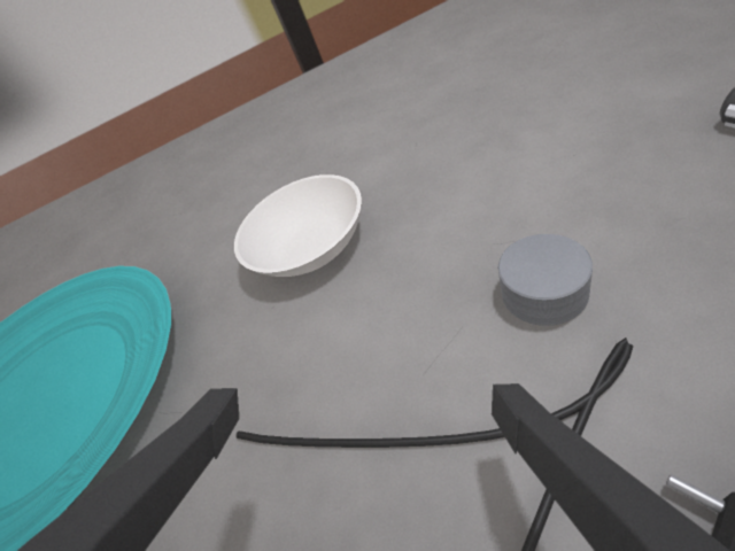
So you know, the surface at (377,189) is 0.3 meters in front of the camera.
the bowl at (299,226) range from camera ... 0.296 meters.
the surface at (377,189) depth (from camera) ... 0.3 meters.
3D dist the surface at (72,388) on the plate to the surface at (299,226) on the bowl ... 0.182 meters.
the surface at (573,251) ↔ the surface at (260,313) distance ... 0.181 meters.
